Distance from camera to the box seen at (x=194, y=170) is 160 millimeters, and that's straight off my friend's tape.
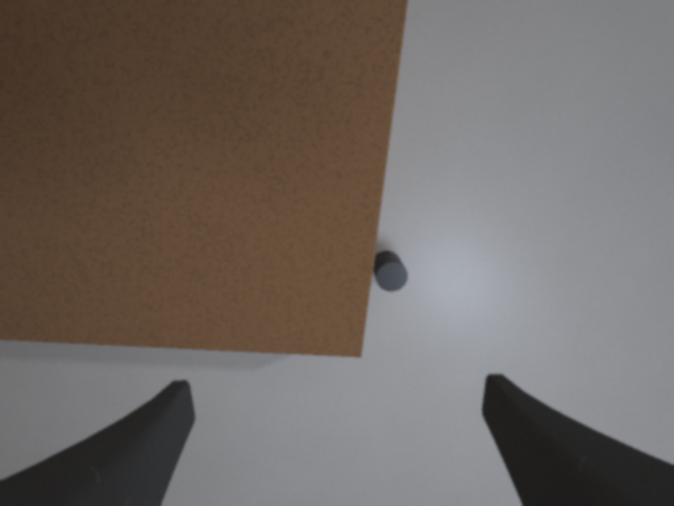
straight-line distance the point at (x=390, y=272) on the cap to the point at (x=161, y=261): 109 millimeters
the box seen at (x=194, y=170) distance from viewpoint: 160 millimeters
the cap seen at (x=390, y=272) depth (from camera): 193 millimeters
